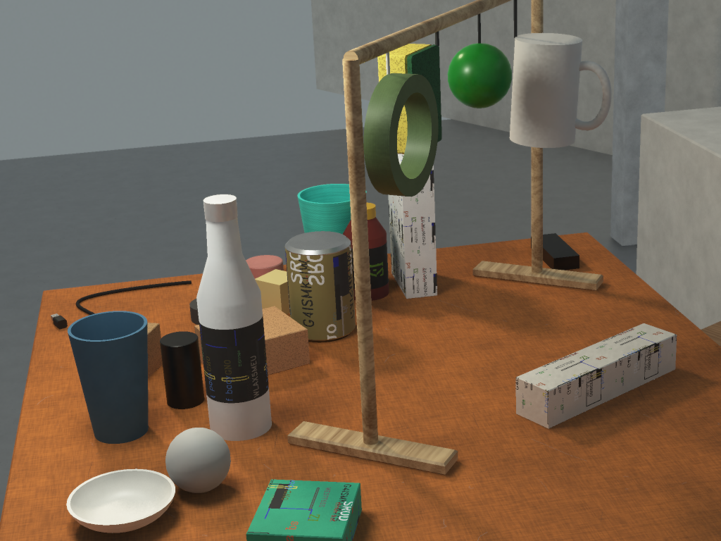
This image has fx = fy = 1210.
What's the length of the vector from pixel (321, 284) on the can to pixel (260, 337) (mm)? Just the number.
212
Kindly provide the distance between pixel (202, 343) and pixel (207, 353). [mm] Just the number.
11
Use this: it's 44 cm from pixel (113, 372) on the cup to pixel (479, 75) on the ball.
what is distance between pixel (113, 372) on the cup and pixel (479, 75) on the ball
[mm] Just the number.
440
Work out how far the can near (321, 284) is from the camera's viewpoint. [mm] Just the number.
1259
